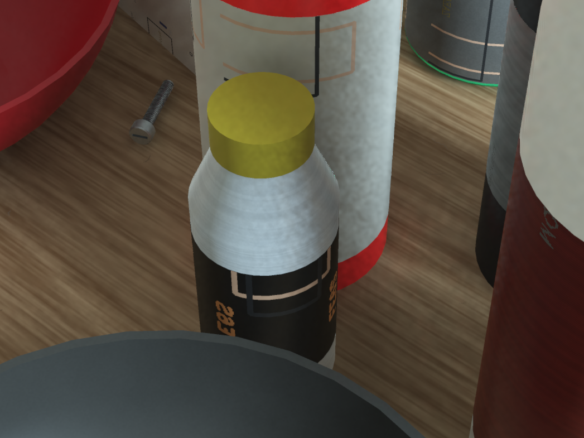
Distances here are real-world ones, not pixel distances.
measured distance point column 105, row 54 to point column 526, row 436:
28.8 cm.
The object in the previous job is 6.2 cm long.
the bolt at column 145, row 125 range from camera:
50.4 cm.
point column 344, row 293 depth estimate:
45.7 cm.
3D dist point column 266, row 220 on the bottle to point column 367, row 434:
6.7 cm.
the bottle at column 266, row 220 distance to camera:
36.3 cm.
